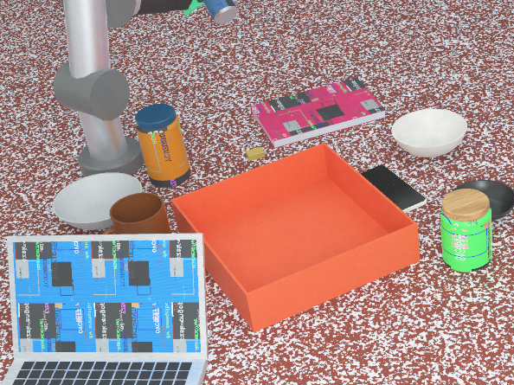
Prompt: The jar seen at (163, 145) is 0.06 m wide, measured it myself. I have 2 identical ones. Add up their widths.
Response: 0.12 m

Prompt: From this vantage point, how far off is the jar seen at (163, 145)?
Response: 1.4 m

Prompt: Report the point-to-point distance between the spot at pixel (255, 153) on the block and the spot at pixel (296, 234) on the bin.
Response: 0.21 m

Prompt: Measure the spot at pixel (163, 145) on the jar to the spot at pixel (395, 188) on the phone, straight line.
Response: 0.33 m

